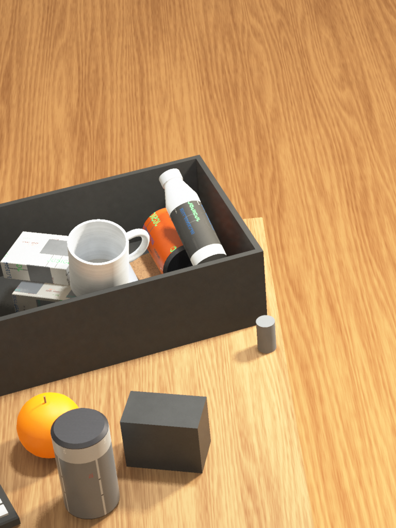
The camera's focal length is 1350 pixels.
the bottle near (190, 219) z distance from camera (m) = 1.79
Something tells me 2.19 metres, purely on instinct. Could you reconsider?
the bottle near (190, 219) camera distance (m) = 1.79
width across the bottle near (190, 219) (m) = 0.04
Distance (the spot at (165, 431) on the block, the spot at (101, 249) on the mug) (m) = 0.31
